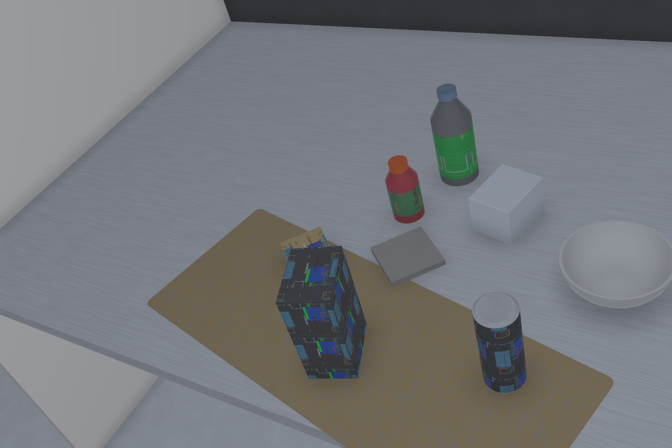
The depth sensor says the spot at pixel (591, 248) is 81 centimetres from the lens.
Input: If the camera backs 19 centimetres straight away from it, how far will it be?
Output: 100 centimetres.
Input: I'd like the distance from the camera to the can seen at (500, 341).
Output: 66.1 centimetres.
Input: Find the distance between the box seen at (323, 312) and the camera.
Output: 70.5 centimetres.
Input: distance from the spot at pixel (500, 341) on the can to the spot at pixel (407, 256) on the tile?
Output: 23.7 centimetres.
